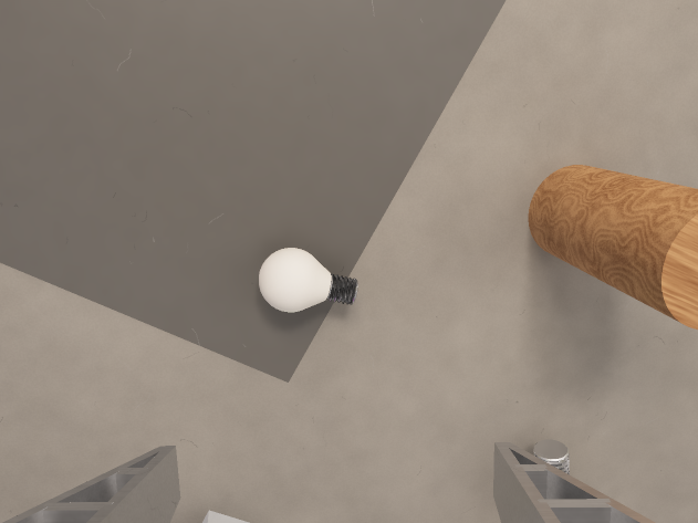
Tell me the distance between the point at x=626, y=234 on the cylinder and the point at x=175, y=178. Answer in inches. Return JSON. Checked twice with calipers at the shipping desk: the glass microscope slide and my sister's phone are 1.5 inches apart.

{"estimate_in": 6.7}

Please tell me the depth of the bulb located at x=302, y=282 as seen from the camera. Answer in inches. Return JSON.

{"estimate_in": 8.7}

